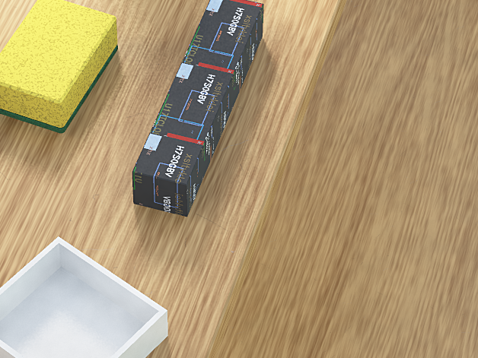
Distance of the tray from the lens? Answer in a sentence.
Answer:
The depth of the tray is 128 cm.
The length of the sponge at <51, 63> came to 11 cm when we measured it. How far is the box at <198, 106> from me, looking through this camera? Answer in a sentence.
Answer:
Relative to the camera, the box at <198, 106> sits at a depth of 132 cm.
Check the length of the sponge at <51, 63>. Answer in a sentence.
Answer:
The true length of the sponge at <51, 63>, not its pixel size, is 11 cm.
